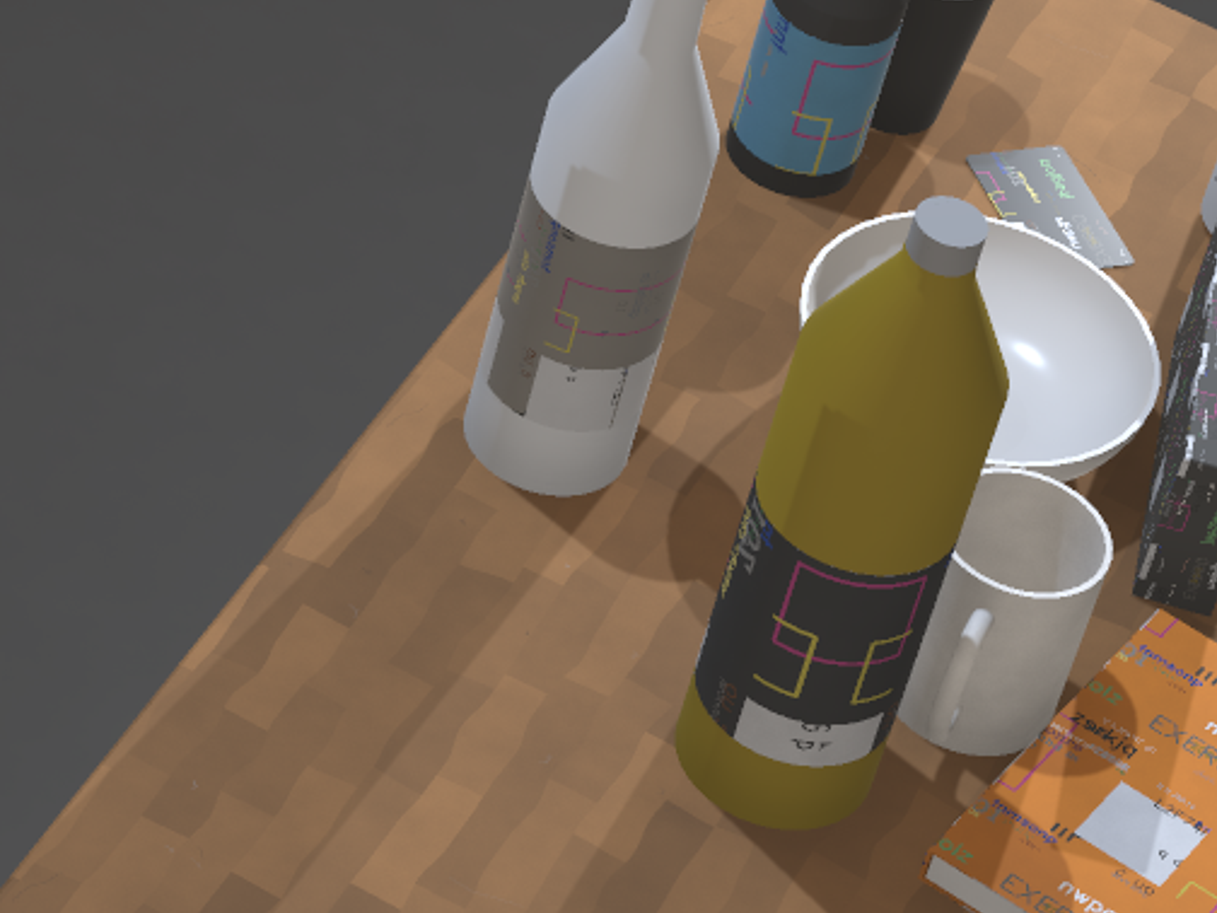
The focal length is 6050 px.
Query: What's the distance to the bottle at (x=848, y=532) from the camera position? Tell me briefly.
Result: I'd say 2.45 m.
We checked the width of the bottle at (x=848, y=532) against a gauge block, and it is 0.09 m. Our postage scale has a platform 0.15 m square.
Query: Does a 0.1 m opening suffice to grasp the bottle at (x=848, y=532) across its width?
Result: yes
